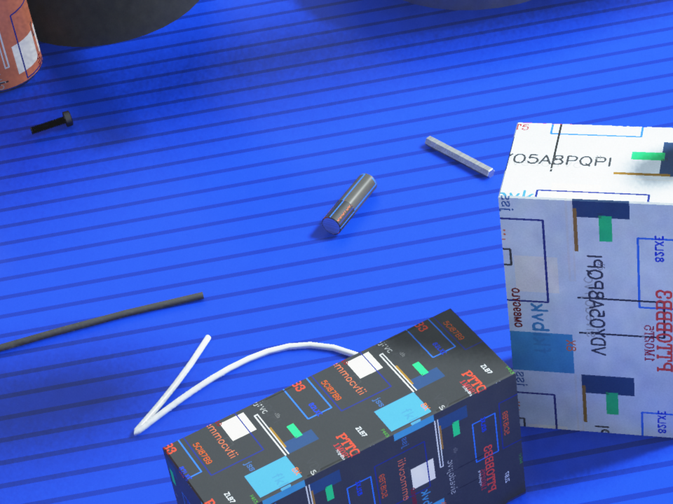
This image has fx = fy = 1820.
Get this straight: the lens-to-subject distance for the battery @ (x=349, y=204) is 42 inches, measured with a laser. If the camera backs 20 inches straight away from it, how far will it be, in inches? 62
